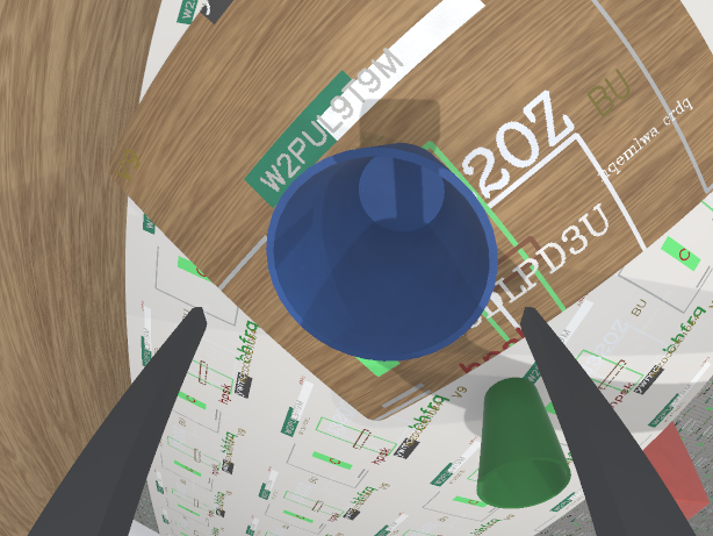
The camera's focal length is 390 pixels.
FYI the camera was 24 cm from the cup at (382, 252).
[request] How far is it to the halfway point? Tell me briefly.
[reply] It works out to 12 cm.
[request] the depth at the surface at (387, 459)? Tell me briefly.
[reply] It's 38.7 cm away.
